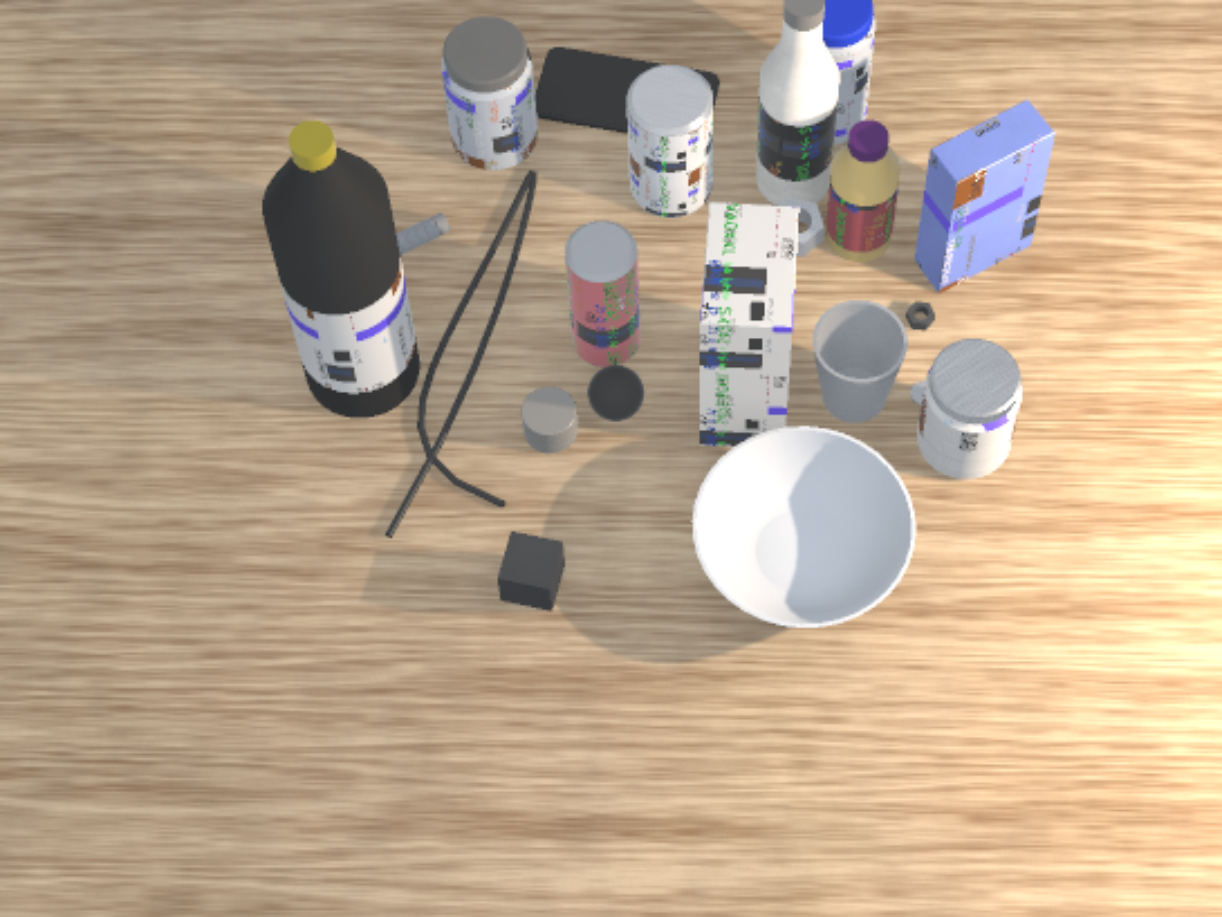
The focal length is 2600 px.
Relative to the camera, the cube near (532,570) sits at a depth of 6 ft.
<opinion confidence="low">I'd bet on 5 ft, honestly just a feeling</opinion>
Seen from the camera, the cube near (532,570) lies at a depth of 6 ft.
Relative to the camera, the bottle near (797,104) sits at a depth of 6 ft.
